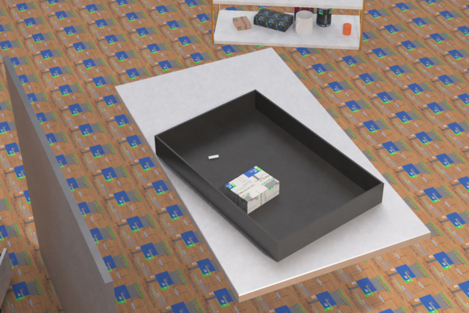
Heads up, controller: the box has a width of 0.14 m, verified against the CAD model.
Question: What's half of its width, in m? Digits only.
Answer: 0.07

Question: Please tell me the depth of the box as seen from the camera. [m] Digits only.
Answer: 2.82

